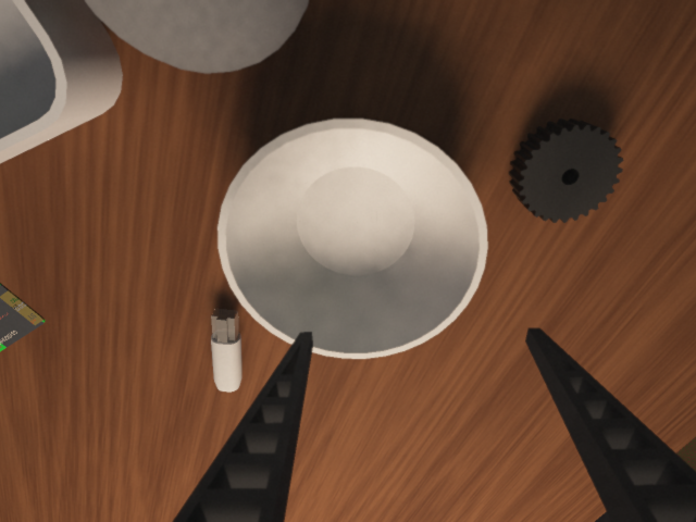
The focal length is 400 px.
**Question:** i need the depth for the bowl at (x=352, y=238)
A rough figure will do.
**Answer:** 18 cm from the camera.

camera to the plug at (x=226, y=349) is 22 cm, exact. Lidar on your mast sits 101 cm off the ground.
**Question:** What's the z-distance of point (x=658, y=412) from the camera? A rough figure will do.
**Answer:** That's 24 cm.

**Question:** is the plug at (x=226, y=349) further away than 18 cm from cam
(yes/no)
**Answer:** yes

